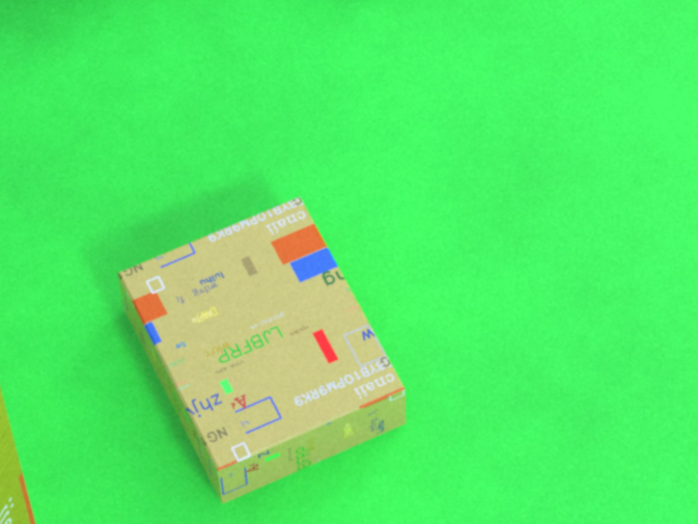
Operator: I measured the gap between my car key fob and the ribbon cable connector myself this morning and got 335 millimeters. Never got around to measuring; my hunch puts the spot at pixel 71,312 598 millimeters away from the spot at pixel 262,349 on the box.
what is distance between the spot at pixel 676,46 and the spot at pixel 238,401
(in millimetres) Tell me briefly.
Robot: They're about 227 millimeters apart.
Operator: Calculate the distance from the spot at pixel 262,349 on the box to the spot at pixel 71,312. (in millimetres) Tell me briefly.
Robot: It comes to 81 millimeters.
